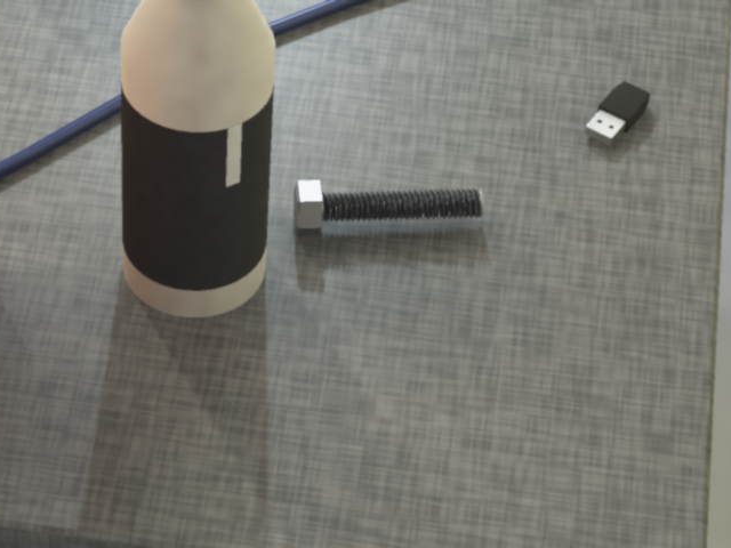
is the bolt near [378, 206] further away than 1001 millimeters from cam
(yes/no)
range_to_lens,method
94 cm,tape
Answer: no
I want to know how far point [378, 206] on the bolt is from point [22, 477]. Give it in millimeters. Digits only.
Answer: 158
